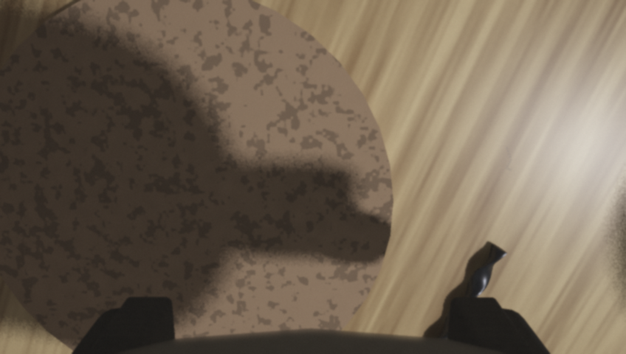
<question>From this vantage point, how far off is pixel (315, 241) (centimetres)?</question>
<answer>Looks like 12 cm.</answer>
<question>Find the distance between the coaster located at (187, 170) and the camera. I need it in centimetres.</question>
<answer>12 cm or so.</answer>
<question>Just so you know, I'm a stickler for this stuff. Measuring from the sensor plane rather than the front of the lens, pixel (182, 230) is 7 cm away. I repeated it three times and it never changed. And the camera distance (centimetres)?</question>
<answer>The depth is 7 cm.</answer>
